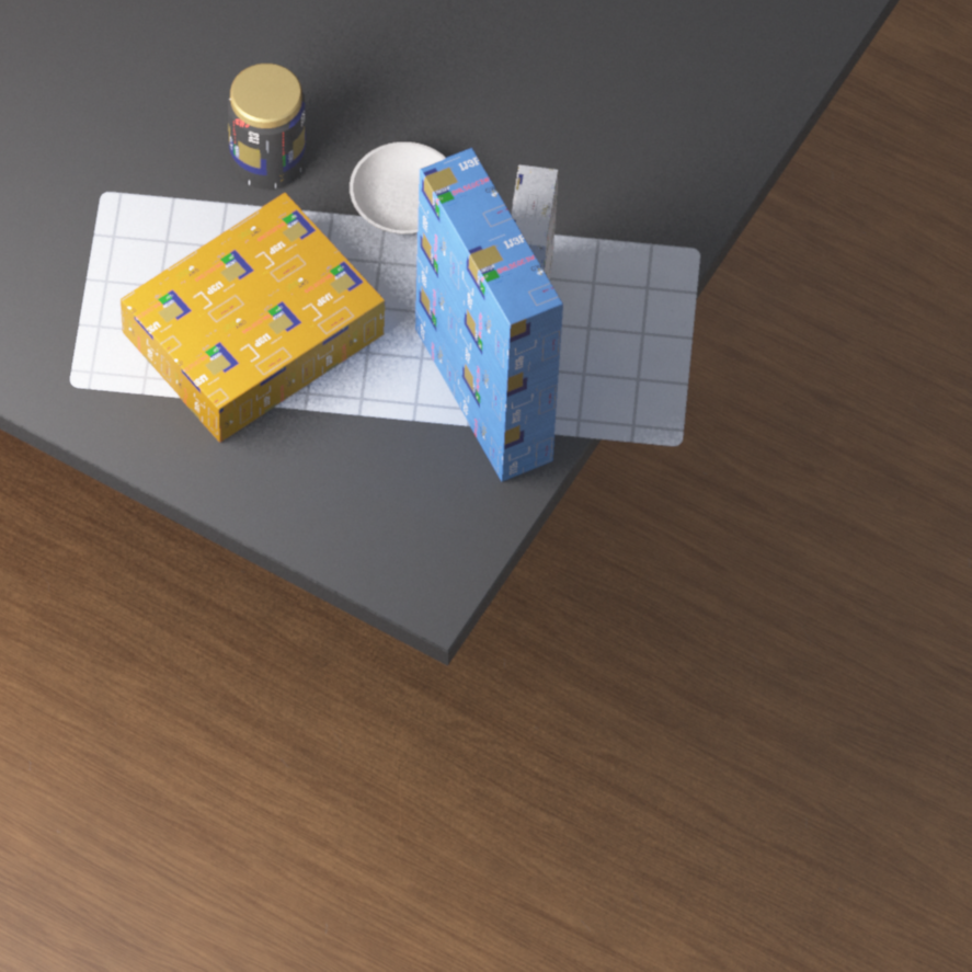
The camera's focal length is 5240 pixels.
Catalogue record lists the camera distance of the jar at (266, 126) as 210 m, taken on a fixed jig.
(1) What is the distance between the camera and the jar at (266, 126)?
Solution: I think there's been a mix-up: it looks like 5.26 m, not 210 m.
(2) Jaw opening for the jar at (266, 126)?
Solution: 0.08 m
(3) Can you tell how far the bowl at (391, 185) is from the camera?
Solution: 5.36 m
